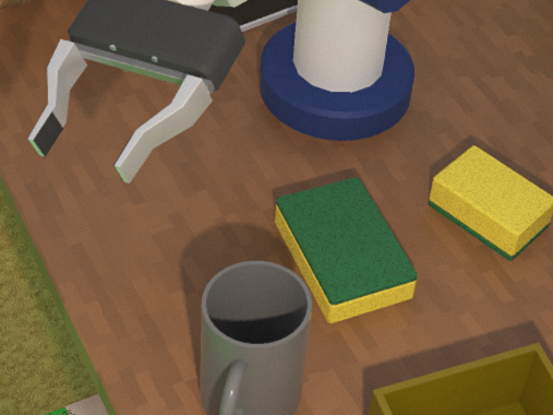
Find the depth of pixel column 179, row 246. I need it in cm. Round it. 100 cm
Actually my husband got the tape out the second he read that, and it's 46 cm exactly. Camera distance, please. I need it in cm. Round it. 46 cm
